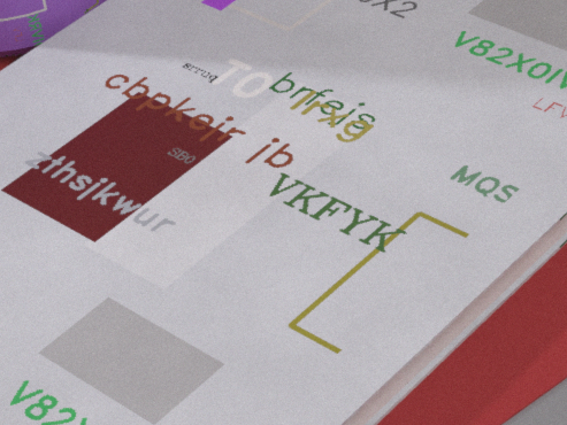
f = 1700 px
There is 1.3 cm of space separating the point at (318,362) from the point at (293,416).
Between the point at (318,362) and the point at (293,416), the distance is 1.3 cm.
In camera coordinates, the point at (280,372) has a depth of 29.3 cm.
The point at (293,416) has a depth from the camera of 28.5 cm.
